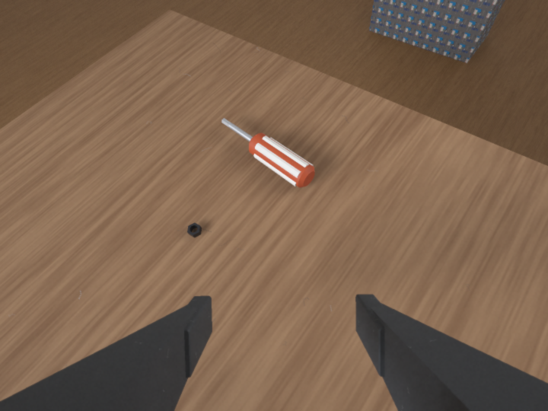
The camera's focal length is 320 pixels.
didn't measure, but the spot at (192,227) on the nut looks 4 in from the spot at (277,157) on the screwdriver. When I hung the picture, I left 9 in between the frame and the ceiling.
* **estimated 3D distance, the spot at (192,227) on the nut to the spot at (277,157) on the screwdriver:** 3 in
